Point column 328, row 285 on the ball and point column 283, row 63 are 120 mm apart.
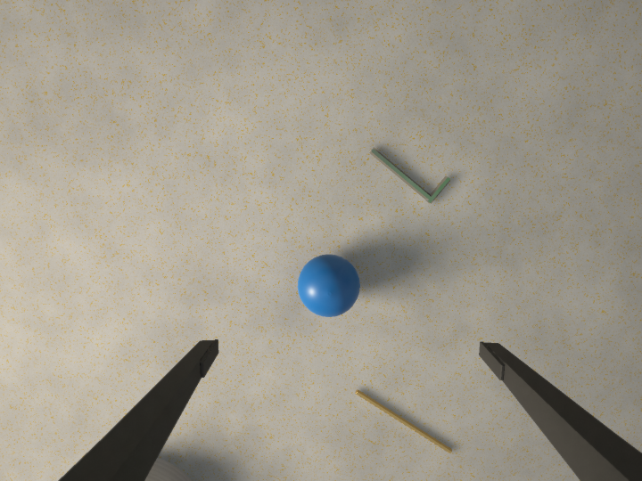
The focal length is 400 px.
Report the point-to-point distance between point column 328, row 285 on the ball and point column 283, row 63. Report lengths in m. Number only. 0.12
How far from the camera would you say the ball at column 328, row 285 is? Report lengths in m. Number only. 0.195
